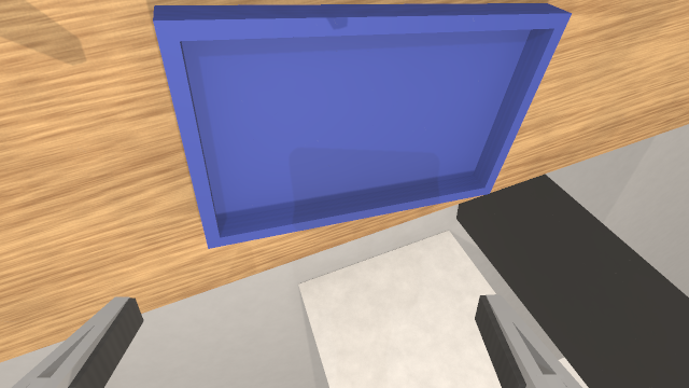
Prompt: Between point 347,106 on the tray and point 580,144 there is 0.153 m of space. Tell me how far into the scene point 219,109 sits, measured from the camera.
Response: 0.124 m

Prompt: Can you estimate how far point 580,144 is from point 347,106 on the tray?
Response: 0.153 m

